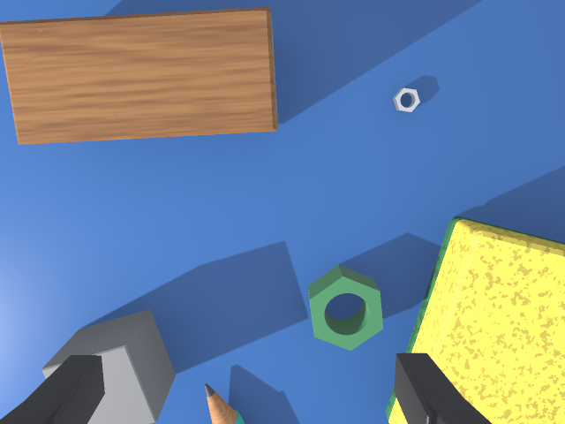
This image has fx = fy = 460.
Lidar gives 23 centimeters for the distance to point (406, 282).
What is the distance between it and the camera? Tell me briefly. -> You said it's 23 centimeters.
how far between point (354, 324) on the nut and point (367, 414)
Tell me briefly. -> 6 centimeters
